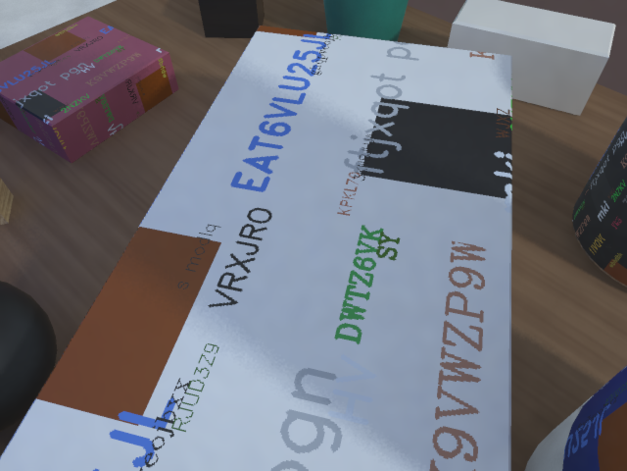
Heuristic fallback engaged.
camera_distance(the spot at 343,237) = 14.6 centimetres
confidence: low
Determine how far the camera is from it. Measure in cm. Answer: about 15.9 centimetres
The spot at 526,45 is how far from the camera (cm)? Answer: about 27.8 centimetres
